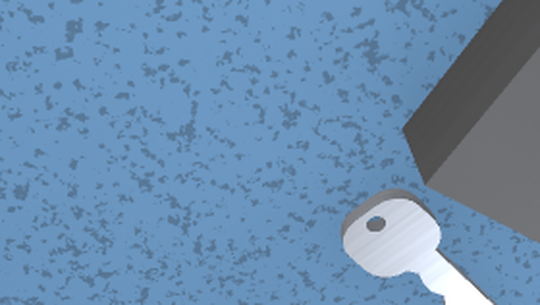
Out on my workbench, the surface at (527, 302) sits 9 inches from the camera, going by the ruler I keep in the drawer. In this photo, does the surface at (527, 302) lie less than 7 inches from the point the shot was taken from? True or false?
false
